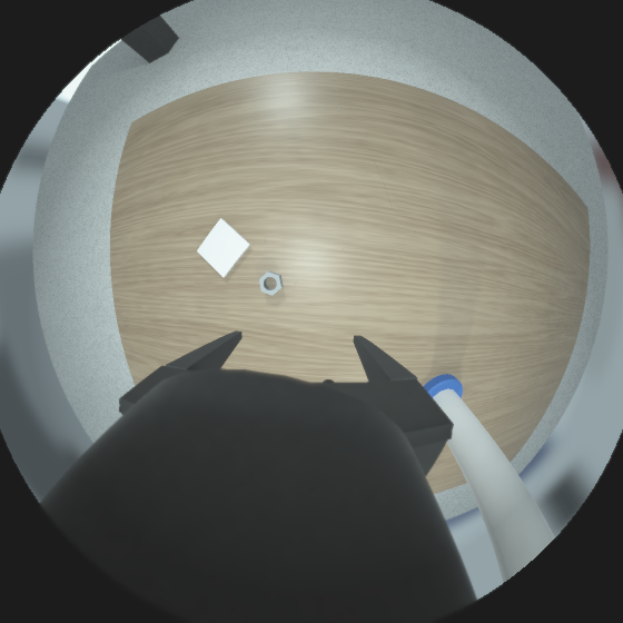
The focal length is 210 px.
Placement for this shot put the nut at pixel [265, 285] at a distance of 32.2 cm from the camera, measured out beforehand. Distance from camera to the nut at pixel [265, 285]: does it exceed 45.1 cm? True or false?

false

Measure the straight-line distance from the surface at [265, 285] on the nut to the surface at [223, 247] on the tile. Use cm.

I get 9.7 cm.

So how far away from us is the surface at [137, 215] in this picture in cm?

30 cm from the camera.

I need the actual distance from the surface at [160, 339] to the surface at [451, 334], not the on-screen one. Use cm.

I get 60.6 cm.

